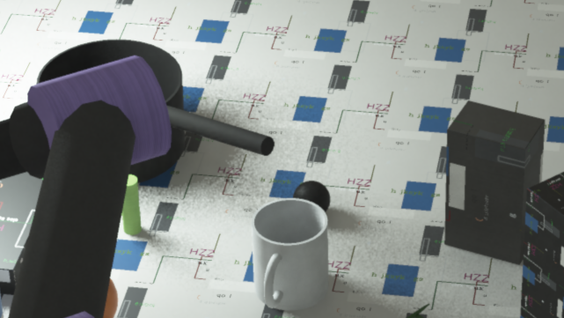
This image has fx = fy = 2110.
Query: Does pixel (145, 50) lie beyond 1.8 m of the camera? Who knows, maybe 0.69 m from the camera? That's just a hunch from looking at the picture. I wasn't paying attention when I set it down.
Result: Yes.
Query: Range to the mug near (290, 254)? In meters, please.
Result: About 2.22 m.
